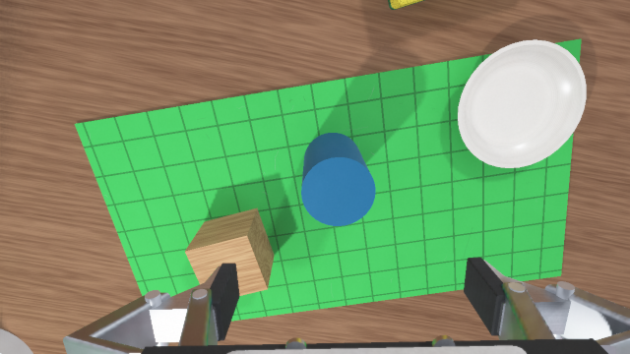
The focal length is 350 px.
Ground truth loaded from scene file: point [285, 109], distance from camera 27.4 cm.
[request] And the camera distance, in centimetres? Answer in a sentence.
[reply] In camera coordinates, point [285, 109] has a depth of 27.4 cm.
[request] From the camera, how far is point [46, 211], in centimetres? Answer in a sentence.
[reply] Along the camera's viewing axis, point [46, 211] is 30.5 cm out.
